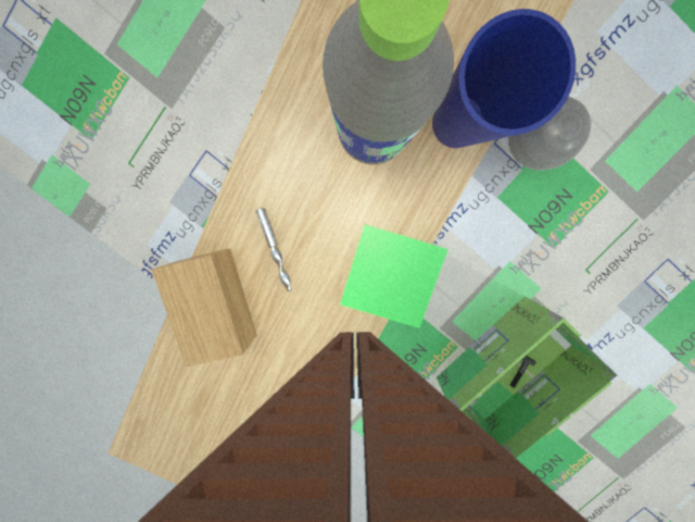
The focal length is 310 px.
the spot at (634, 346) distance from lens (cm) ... 31
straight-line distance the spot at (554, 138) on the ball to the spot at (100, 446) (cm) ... 196
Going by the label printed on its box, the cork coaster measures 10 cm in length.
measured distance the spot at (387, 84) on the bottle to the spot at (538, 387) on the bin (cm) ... 32
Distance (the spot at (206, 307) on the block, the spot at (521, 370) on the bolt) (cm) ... 31
